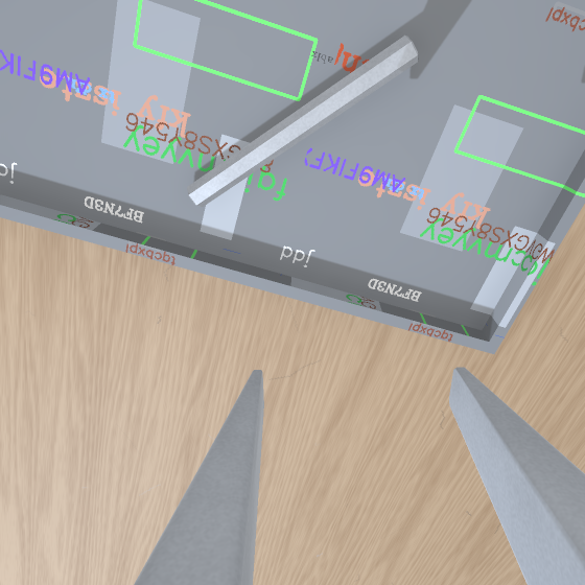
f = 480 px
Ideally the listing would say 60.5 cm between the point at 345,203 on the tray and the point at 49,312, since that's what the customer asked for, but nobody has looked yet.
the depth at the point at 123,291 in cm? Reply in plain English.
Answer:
It's roughly 19 cm from the lens.
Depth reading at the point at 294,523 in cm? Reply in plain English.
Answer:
Roughly 25.1 cm from the viewpoint.
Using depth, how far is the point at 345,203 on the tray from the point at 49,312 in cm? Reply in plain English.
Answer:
About 12.8 cm apart.
